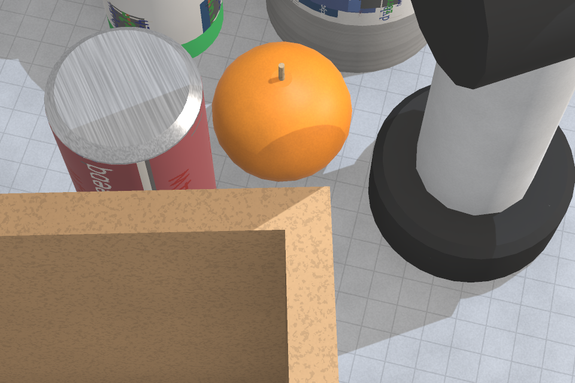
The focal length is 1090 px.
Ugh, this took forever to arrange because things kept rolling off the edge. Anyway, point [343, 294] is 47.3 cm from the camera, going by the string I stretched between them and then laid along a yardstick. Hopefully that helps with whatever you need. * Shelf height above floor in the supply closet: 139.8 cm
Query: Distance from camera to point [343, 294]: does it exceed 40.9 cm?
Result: Yep
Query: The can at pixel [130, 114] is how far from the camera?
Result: It's 35.8 cm away.
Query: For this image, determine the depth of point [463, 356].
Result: The depth is 46.1 cm.
